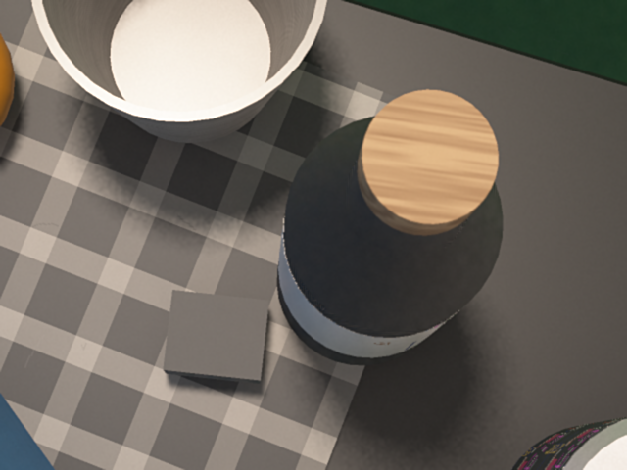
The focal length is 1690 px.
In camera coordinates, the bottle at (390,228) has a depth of 39 cm.
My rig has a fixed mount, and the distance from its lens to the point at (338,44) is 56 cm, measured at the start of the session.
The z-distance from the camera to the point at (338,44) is 56 cm.
